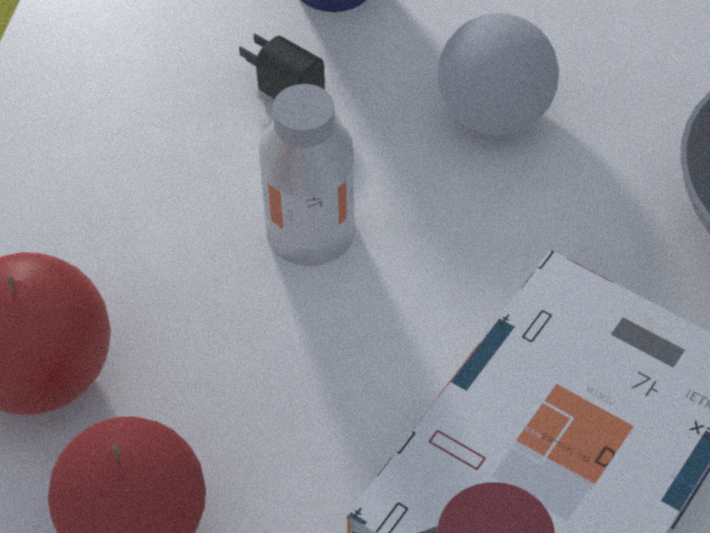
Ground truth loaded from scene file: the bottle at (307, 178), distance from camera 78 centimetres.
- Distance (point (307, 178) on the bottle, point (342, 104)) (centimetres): 13
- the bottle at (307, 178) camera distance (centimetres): 78
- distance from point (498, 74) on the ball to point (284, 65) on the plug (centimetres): 12
